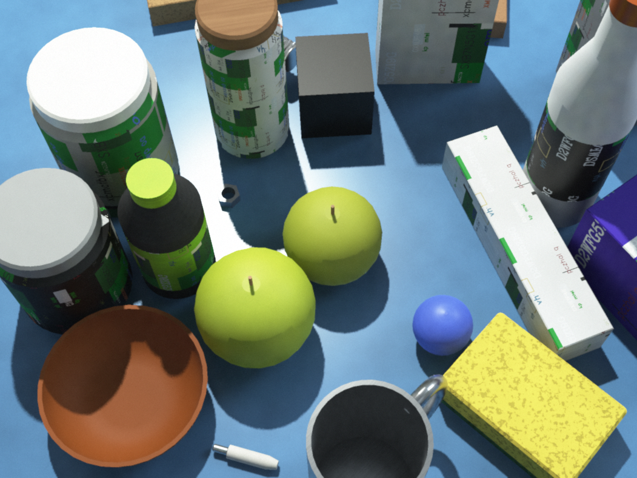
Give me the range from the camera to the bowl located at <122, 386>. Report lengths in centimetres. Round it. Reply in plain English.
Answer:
The depth at the bowl located at <122, 386> is 64cm.
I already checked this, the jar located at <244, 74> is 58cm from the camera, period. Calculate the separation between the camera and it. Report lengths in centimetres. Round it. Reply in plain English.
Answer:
Measured from the camera, the jar located at <244, 74> is 58cm away.
